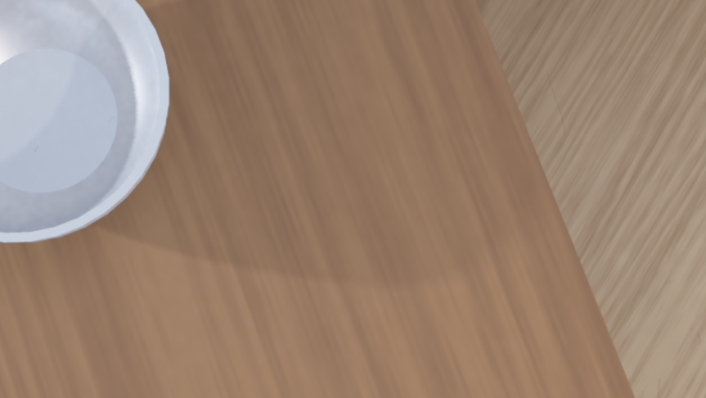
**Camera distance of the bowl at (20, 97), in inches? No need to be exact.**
24

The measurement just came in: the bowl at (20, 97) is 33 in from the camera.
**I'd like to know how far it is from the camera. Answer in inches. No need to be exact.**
33

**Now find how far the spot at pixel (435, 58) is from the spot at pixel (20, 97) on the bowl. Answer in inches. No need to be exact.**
8

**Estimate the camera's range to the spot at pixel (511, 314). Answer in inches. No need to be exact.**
32

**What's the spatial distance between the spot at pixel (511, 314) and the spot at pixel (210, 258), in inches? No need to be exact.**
6

